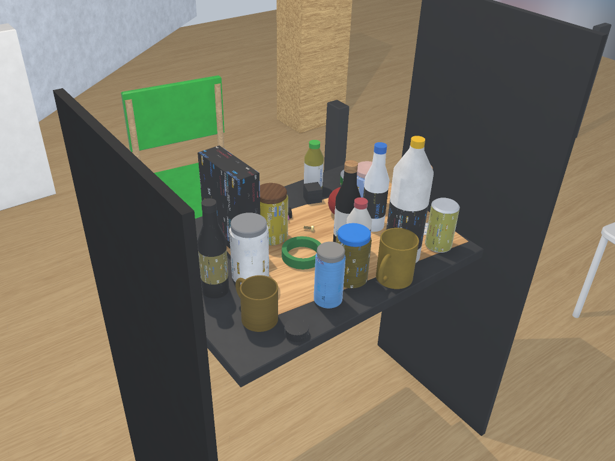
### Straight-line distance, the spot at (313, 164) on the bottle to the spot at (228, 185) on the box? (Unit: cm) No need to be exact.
Roughly 34 cm.

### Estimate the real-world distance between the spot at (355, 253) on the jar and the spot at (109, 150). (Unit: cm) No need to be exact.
Roughly 55 cm.

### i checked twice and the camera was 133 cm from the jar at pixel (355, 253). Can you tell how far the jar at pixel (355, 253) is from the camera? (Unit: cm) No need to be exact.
133 cm.

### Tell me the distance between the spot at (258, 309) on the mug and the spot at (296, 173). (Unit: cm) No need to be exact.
Roughly 246 cm.

